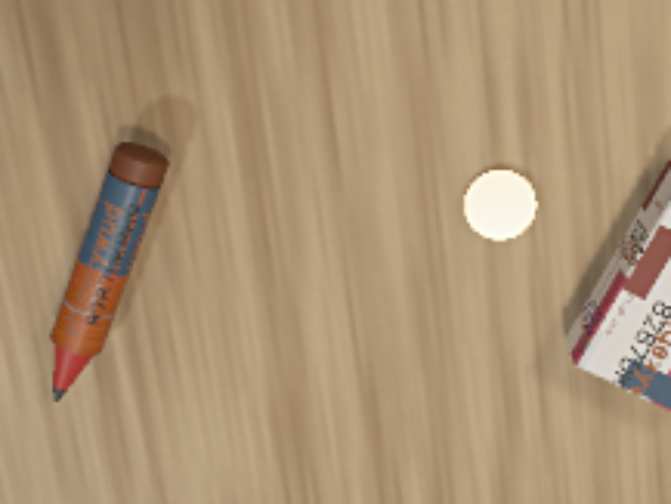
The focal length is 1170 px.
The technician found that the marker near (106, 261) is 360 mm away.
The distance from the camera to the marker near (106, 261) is 360 mm.
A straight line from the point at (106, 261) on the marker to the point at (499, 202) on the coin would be 120 mm long.
